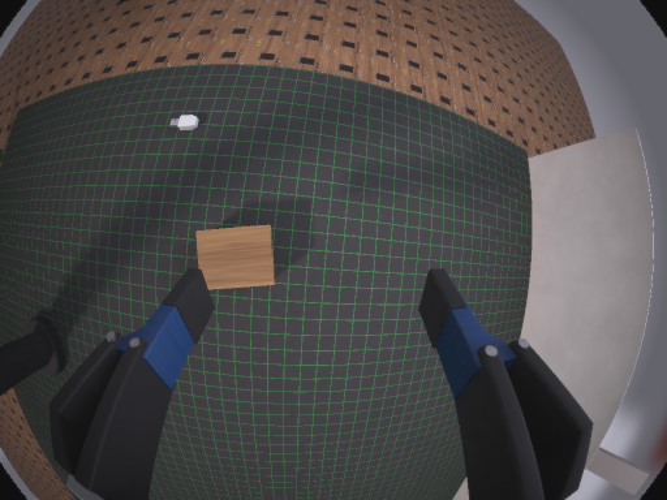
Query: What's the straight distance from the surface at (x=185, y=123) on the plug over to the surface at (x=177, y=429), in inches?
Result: 14.6 inches
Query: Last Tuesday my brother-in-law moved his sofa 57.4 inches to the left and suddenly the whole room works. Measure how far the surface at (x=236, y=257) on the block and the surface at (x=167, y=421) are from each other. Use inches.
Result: 10 inches
